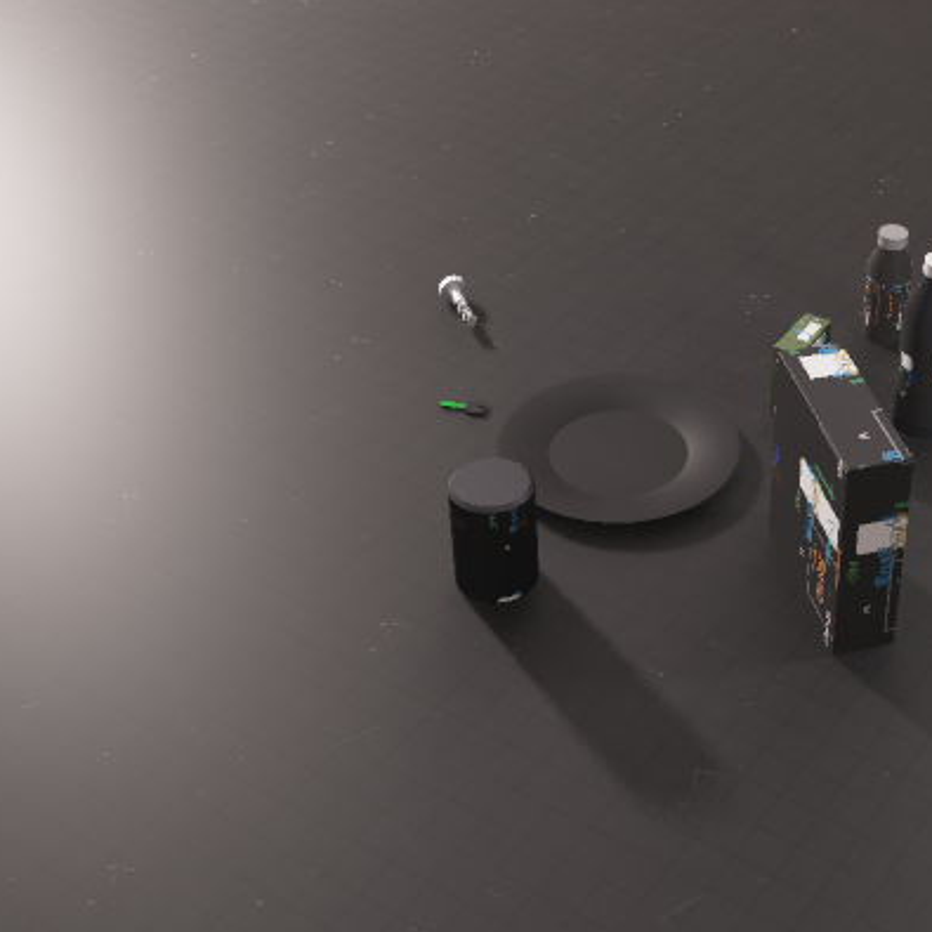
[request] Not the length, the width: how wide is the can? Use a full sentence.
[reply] The span of the can from edge to edge is 0.07 m.
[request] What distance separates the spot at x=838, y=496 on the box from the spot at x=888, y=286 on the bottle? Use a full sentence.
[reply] The distance from the spot at x=838, y=496 on the box to the spot at x=888, y=286 on the bottle is 0.47 m.
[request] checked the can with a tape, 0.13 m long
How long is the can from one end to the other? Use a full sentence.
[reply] The true length of the can, not its pixel size, is 0.13 m.
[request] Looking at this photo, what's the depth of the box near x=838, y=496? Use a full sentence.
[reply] The depth of the box near x=838, y=496 is 1.5 m.
